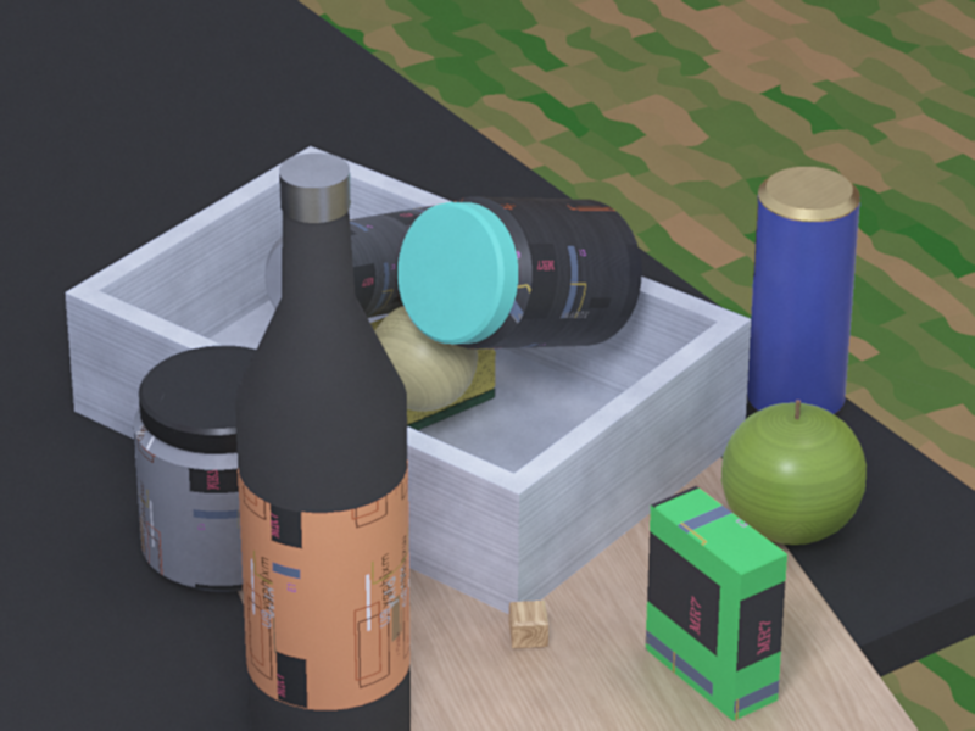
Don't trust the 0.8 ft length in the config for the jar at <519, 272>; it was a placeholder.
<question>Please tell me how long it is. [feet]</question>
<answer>approximately 0.4 ft</answer>
